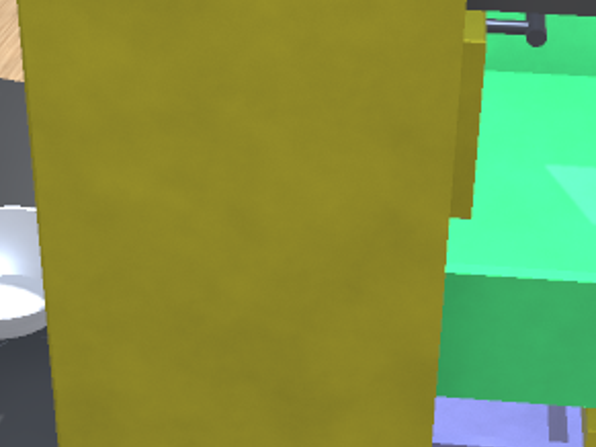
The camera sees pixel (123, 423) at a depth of 93.6 cm.
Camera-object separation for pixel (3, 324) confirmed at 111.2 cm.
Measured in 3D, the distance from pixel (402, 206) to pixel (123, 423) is 21.4 cm.
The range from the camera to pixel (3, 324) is 111.2 cm.
